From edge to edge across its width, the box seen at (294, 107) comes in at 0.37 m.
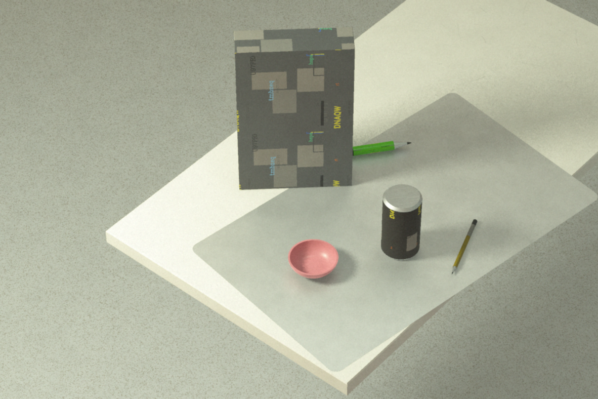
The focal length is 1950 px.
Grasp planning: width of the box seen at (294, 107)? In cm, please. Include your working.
Physical size ≈ 37.0 cm (from the question)
Answer: 37.0 cm
